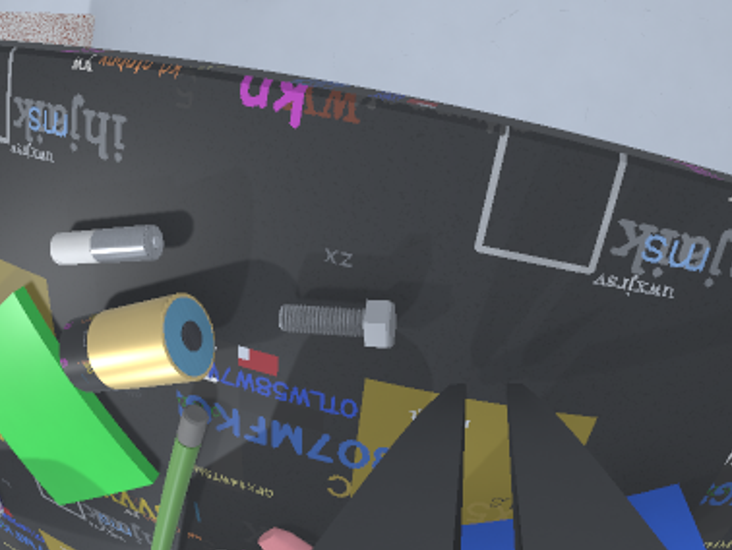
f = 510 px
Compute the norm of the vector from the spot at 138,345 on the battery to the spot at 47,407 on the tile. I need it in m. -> 0.102 metres
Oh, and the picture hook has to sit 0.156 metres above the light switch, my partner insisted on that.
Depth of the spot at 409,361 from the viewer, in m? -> 0.15 metres
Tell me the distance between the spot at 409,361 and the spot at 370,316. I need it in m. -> 0.024 metres
